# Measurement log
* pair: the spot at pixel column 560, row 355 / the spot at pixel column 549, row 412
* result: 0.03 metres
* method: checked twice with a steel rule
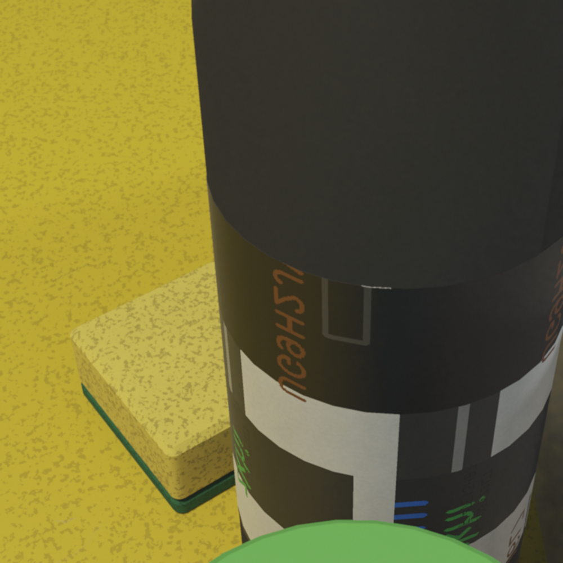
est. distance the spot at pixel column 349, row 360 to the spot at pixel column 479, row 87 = 0.082 metres
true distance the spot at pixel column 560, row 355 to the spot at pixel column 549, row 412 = 0.03 metres
